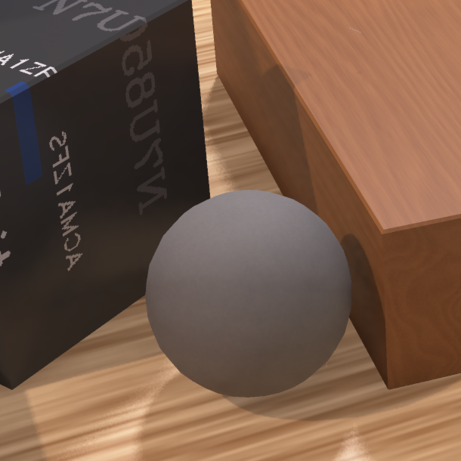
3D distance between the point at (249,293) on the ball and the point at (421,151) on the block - 2.2 inches
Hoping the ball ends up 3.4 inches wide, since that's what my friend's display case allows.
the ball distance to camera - 13.4 inches
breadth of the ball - 1.6 inches
